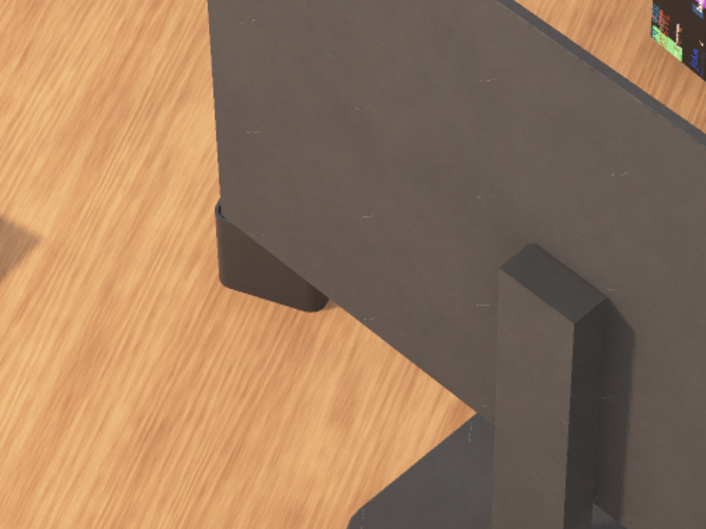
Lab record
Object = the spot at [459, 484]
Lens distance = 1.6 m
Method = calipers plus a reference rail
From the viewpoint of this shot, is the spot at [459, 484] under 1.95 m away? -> Yes.
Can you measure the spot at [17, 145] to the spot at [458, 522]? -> About 0.31 m.
